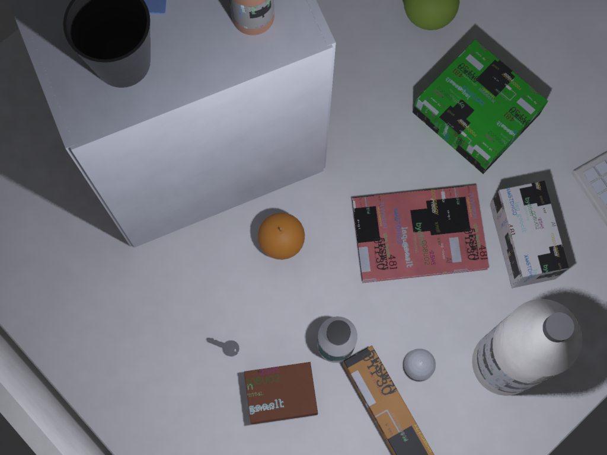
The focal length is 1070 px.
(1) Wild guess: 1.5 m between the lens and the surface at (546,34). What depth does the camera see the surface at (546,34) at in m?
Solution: 1.55
